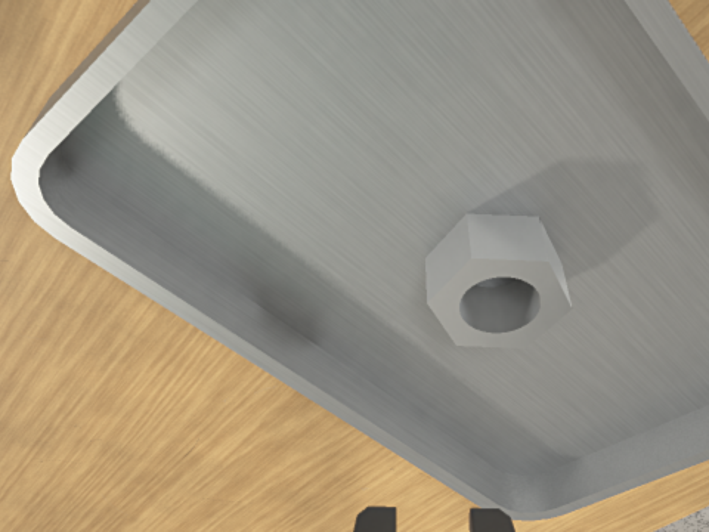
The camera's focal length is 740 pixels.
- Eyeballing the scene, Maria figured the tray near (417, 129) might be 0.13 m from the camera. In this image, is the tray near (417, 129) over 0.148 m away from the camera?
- yes
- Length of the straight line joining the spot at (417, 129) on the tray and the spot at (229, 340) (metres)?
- approx. 0.093 m
